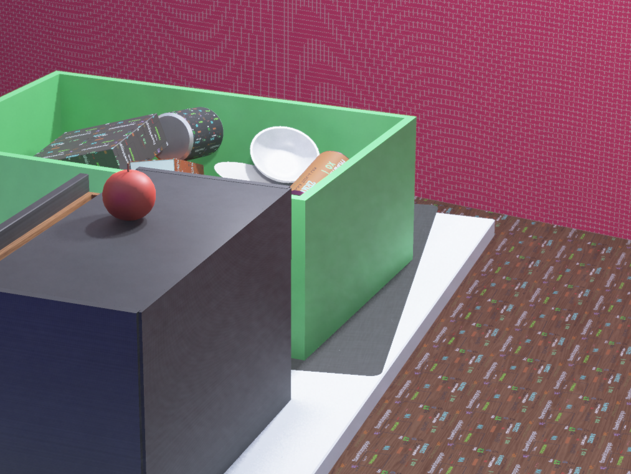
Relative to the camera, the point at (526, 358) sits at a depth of 4.45 m.
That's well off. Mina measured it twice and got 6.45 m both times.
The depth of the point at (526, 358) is 6.45 m.
